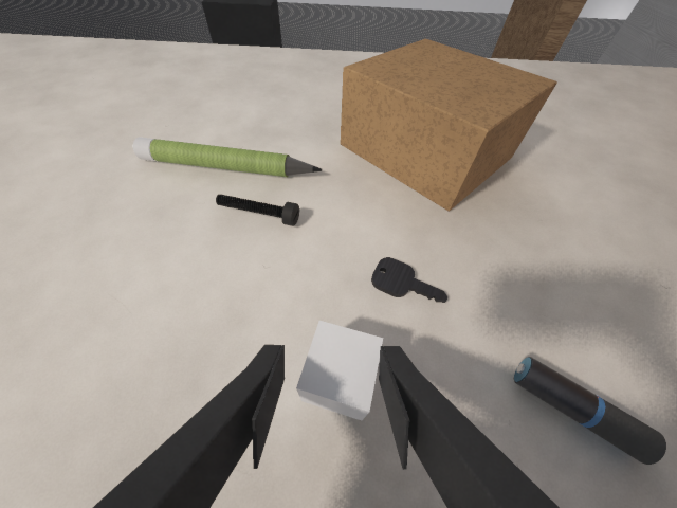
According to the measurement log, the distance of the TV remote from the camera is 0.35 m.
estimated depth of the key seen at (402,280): 0.158 m
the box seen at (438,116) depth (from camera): 0.166 m
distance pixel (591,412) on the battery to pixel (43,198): 0.338 m
